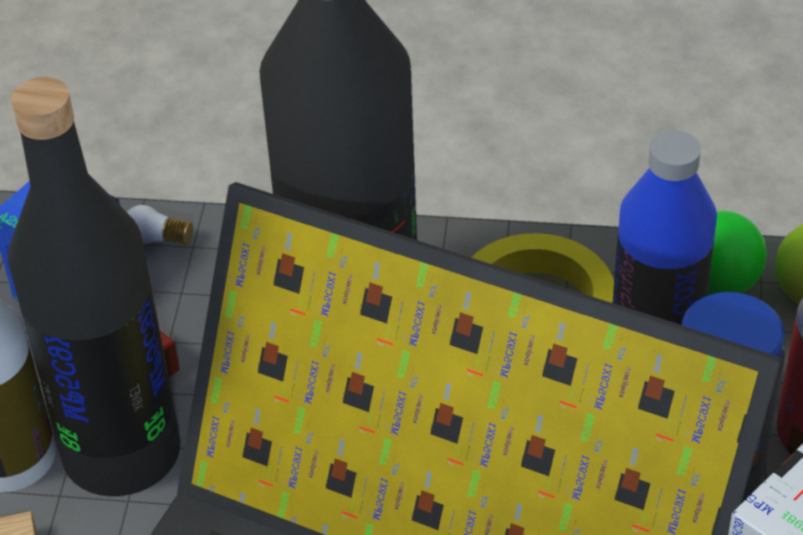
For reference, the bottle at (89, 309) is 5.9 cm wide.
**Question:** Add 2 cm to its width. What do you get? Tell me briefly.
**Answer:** That would be 7.9 cm.

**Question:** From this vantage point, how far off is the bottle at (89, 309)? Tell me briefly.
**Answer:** That's 83.1 cm.

